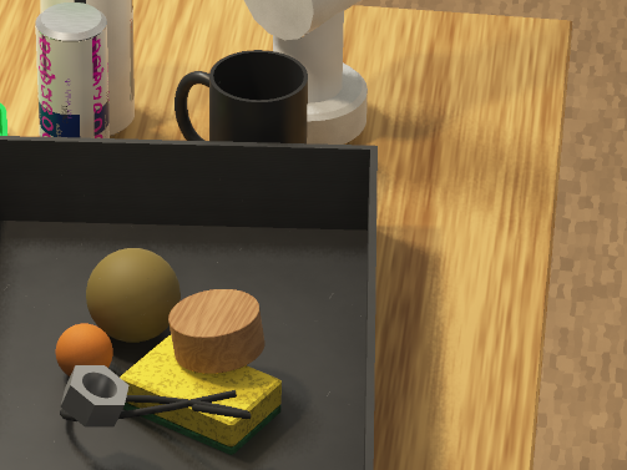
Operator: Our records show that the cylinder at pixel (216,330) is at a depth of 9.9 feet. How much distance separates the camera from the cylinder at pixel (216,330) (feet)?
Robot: 9.9 feet.
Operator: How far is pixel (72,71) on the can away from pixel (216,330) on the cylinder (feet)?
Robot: 1.3 feet.
